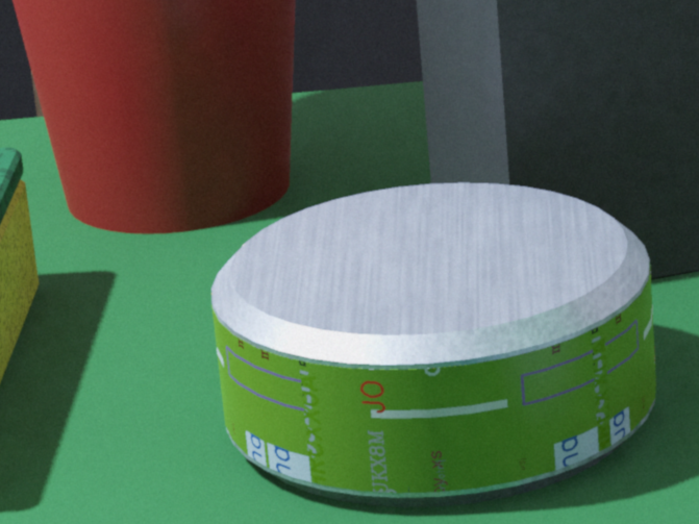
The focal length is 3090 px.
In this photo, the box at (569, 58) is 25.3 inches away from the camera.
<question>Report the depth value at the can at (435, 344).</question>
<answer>approx. 22.1 inches</answer>
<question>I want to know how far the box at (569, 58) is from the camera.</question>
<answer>25.3 inches</answer>
